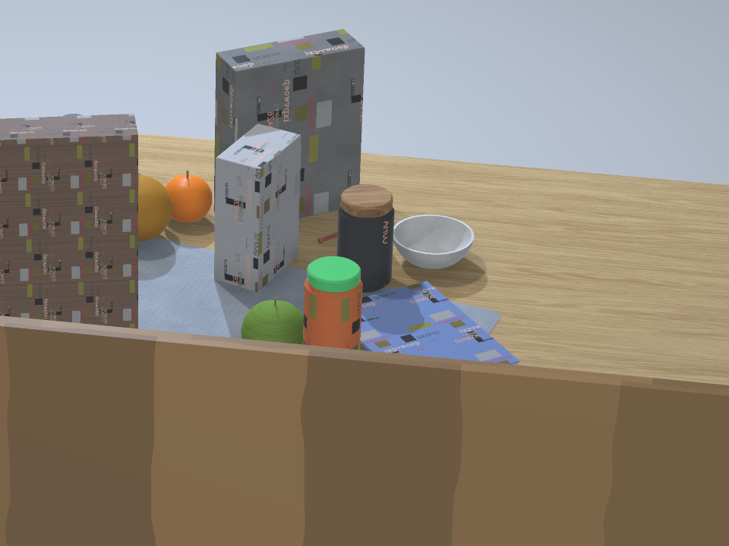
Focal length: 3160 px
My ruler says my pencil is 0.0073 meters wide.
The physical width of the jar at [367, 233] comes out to 0.06 meters.
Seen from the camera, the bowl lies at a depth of 3.83 meters.
